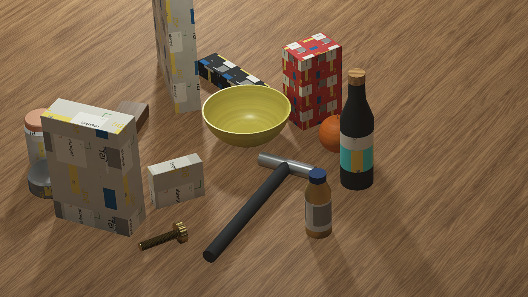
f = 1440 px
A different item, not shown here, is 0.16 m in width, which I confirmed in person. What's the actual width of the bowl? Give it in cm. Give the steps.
Depth ≈ 271.7 cm
Edge pixels: (203, 116), (289, 116)
Size in pixels = 289 − 203 = 86 px
Real size = depth × size in pixels ÷ focal length = 271.7 × 86 ÷ 1440 = 16.2 cm
